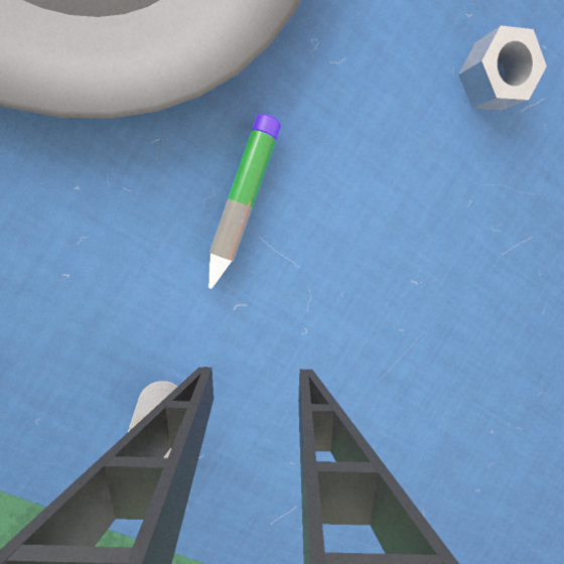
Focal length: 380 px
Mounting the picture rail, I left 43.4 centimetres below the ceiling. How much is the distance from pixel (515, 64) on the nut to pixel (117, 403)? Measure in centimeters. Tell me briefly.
Somewhere around 31.1 centimetres.

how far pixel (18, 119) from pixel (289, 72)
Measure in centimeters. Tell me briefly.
roughly 14.1 centimetres

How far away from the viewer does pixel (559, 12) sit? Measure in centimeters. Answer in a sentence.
It's roughly 24.7 centimetres from the lens.

